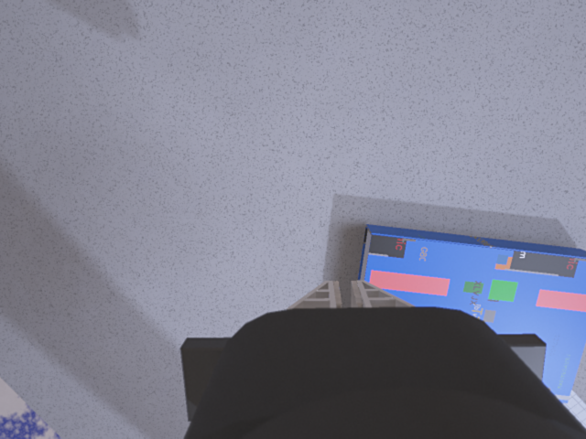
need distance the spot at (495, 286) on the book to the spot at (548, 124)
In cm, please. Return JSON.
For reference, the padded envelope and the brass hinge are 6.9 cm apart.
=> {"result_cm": 13.4}
